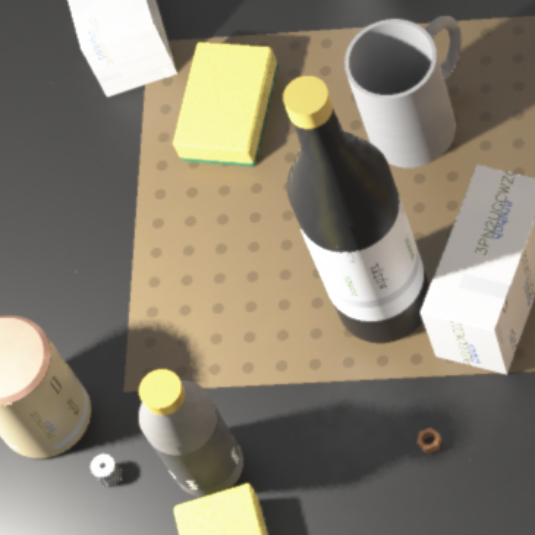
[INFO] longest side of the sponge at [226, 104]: 10 cm
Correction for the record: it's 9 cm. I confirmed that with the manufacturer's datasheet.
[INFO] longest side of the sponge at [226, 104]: 9 cm
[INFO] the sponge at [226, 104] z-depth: 158 cm
